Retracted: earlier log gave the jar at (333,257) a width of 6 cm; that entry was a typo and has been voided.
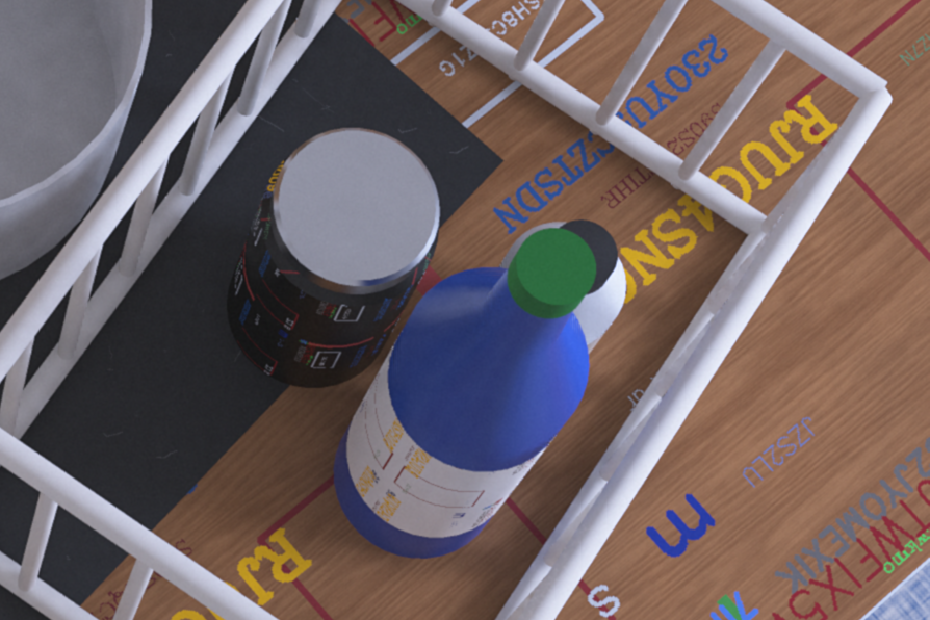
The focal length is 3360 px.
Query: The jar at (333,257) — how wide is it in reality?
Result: 7 cm
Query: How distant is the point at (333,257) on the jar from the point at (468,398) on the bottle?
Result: 11 cm
